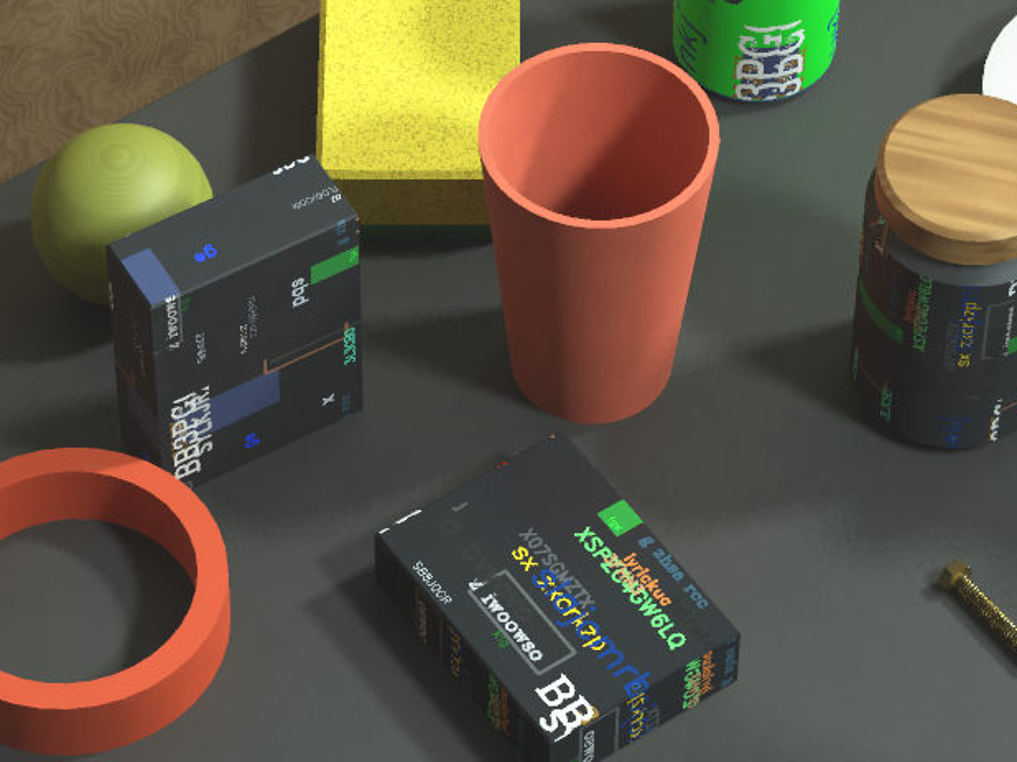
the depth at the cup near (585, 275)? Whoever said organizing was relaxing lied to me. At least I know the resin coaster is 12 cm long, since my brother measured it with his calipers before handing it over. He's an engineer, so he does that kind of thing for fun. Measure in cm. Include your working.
Physical size ≈ 6.3 cm
Endpoints: (490, 210), (694, 254)
Size in pixels = √((694 - 490)² + (254 - 210)²) = 209 px
Focal length ≈ 5350 px
Depth = focal length × physical size / size in pixels = 5350 × 6.3 / 209 = 161.3 cm
